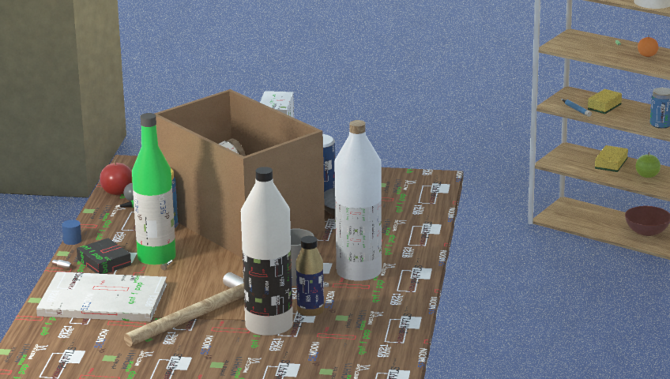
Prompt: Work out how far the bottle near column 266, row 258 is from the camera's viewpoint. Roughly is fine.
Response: approx. 3.4 m

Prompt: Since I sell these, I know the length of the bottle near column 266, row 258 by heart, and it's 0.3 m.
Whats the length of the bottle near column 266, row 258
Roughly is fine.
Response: 0.3 m

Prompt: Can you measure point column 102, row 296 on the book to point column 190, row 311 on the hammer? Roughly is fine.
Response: approx. 0.2 m

